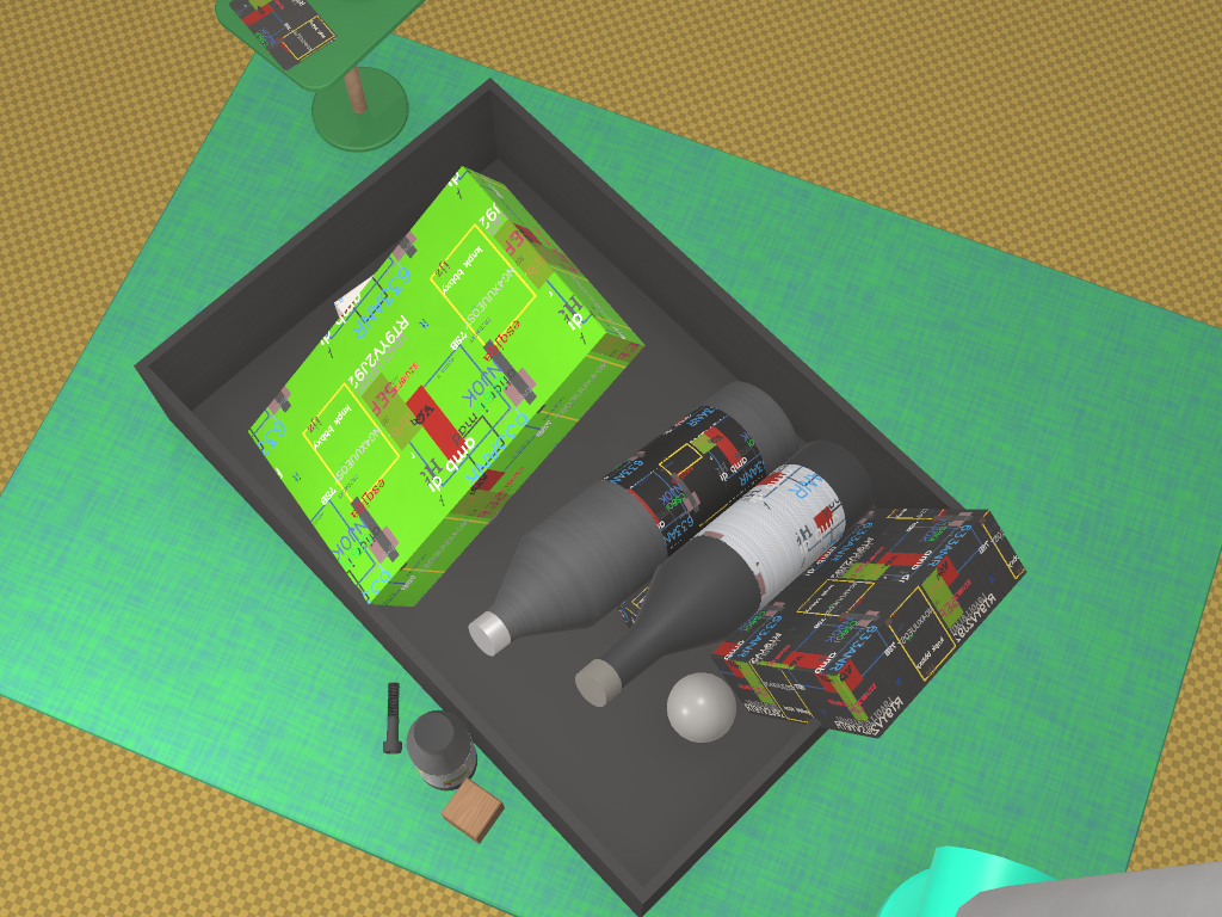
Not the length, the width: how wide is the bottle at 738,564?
0.07 m
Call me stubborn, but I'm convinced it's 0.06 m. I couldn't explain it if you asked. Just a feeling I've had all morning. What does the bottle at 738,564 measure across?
0.07 m
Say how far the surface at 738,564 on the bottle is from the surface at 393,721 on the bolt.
0.33 m
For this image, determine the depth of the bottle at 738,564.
1.24 m
